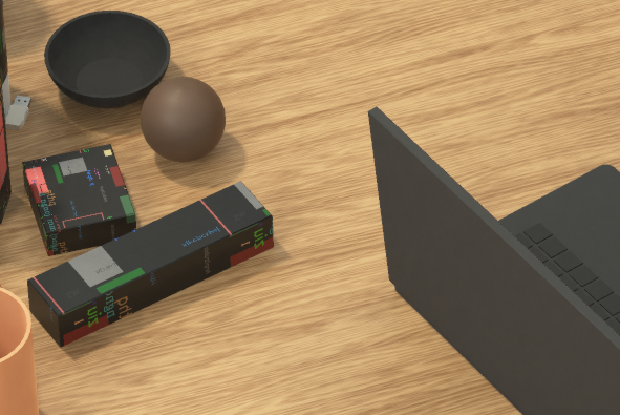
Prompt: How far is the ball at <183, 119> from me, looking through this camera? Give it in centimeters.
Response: 401 centimetres

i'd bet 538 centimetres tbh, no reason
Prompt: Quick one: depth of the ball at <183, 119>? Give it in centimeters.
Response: 401 centimetres

